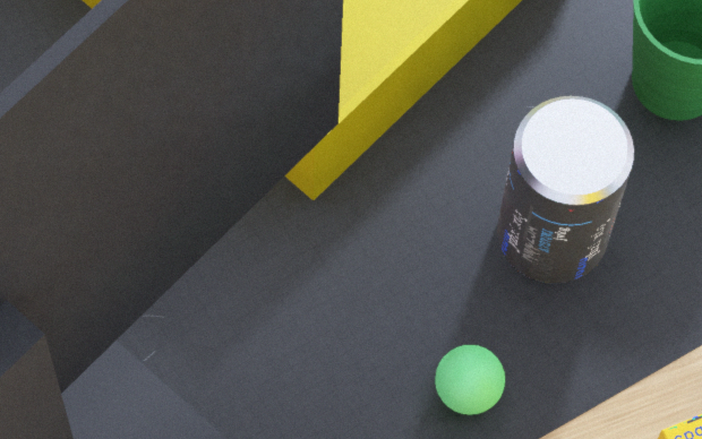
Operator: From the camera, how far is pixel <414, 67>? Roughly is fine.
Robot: It's about 140 cm away.
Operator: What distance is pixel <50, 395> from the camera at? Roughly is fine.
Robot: Roughly 115 cm.
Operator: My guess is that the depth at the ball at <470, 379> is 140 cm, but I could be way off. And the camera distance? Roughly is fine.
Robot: About 134 cm from the camera.
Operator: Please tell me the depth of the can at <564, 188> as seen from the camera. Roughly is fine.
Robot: That's 130 cm.
